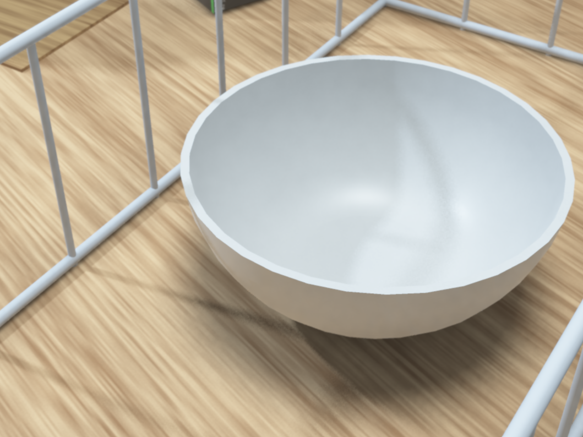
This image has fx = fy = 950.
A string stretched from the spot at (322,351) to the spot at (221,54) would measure 14 centimetres.
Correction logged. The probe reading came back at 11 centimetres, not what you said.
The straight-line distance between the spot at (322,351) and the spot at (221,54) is 11 centimetres.
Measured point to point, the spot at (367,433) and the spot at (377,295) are 4 centimetres apart.
